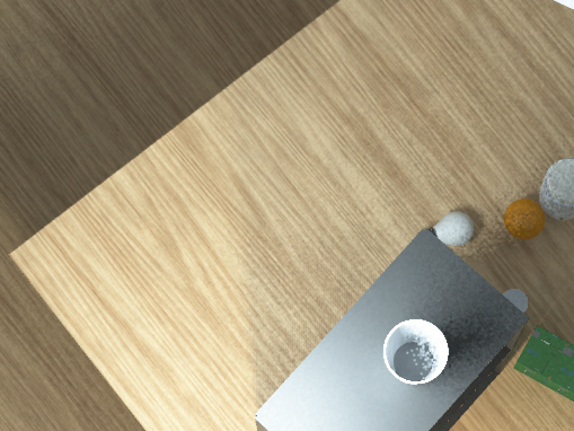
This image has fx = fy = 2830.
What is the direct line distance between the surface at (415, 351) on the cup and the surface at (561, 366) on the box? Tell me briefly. I'd say 0.5 m.
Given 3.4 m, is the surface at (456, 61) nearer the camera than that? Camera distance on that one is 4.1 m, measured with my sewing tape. No.
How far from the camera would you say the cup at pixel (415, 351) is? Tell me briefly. The depth is 3.5 m.
